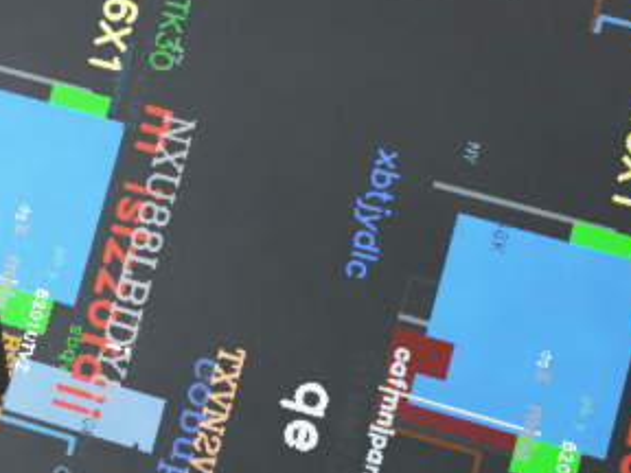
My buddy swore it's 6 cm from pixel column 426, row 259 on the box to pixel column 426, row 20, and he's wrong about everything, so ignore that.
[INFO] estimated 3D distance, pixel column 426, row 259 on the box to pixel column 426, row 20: 4 cm
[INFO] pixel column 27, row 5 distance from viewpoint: 17 cm
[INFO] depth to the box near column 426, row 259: 16 cm
